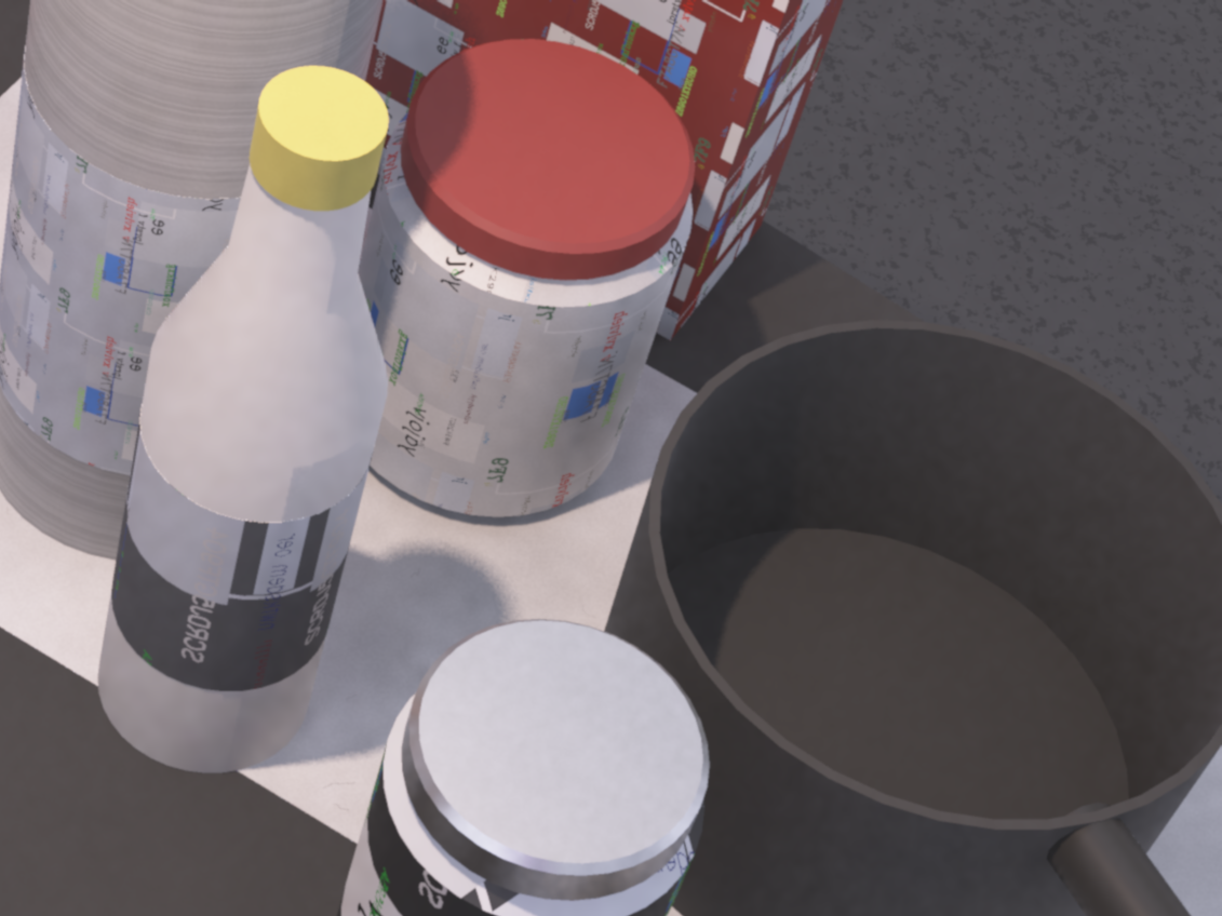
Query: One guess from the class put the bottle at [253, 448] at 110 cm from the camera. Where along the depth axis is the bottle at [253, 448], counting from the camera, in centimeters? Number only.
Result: 82
